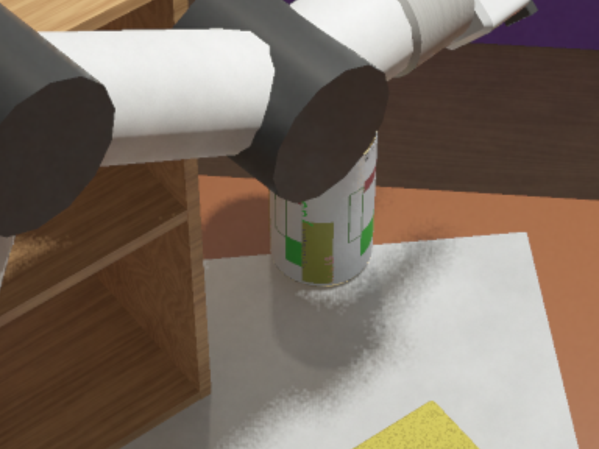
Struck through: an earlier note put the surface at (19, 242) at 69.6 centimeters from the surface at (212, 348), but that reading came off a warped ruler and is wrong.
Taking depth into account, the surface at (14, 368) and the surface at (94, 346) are 5.1 centimeters apart.
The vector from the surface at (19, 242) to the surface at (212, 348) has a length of 21.1 centimeters.
